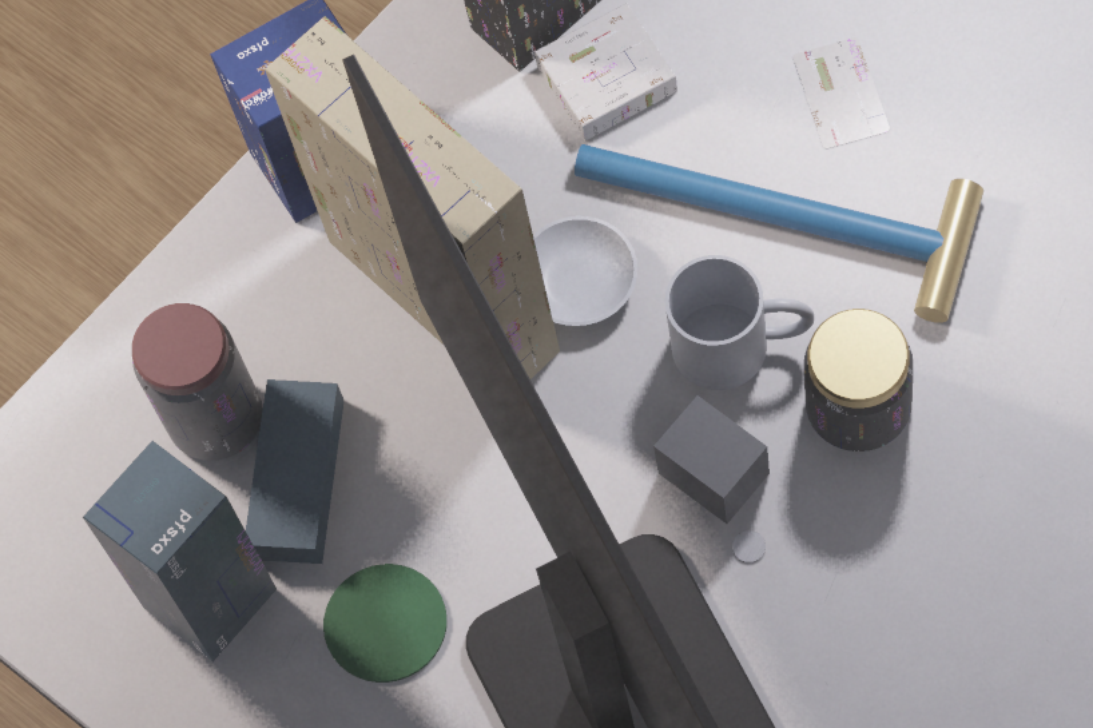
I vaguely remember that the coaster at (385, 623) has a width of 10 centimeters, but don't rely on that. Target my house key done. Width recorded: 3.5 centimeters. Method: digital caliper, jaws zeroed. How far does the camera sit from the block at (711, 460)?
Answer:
Around 234 centimeters.
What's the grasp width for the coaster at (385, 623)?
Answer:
Around 9 centimeters.
